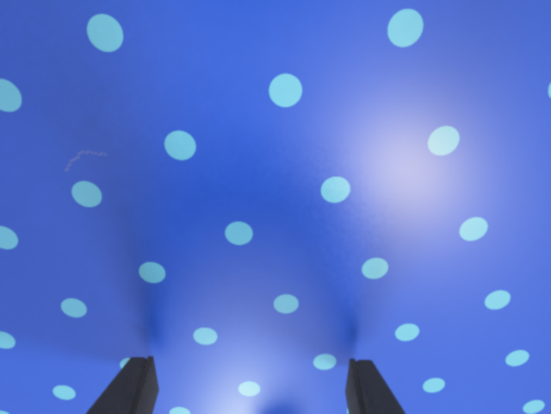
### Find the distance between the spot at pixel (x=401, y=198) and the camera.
about 8 cm

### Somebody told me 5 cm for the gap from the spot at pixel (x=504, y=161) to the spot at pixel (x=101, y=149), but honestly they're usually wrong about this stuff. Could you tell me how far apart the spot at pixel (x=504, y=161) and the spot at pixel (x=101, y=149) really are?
about 8 cm

